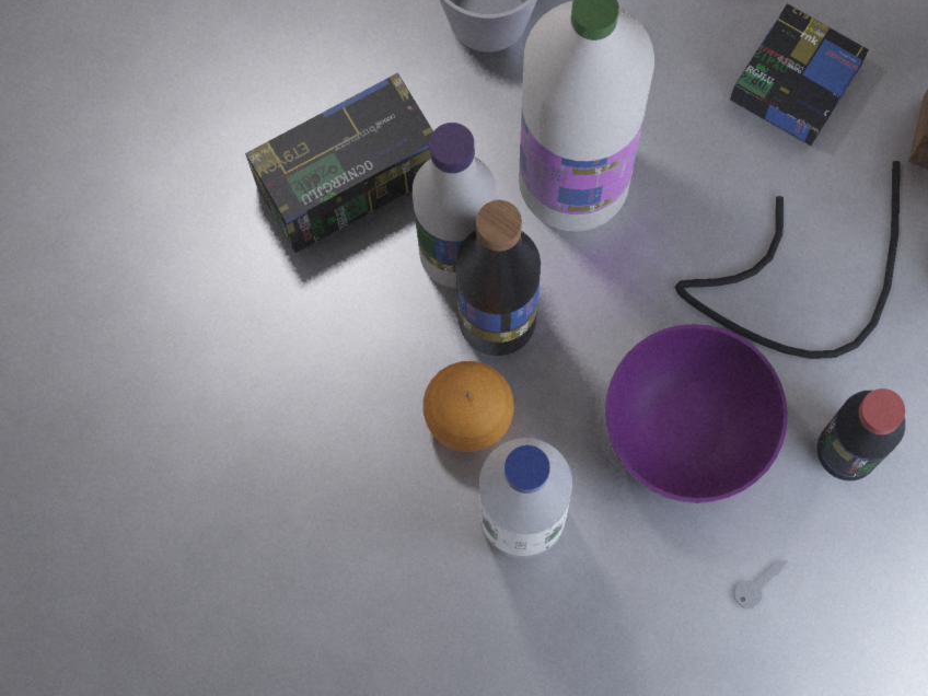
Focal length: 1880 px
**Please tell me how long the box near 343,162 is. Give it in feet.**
0.4 ft

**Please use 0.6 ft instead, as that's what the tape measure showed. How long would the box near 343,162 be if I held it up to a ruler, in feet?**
0.6 ft

